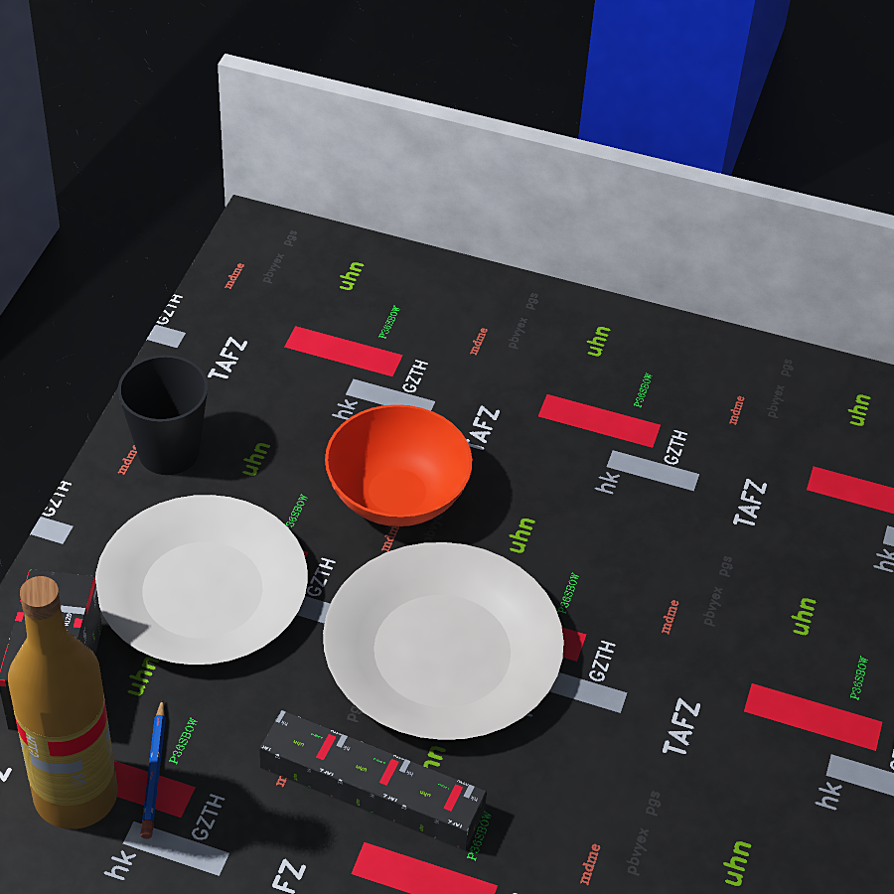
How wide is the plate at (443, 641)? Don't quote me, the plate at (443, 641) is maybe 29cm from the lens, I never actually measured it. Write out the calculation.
Depth ~ 190.5 cm
Edge pixels: (324, 627), (562, 654)
Size in pixels = sqrt((562 - 324)**2 + (654 - 627)**2) = 240 px
Focal length ~ 2030 px
Real size = depth * size in pixels / focal length = 190.5 * 240 / 2030 = 22.5 cm
